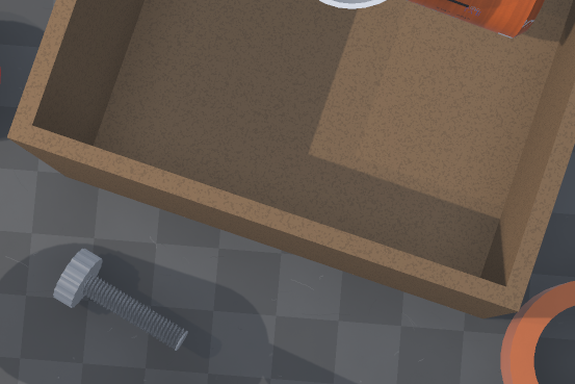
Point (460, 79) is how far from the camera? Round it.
92 centimeters.

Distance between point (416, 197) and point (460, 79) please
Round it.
9 centimeters.

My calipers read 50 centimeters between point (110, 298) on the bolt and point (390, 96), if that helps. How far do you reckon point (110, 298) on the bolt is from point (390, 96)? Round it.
50 centimeters.

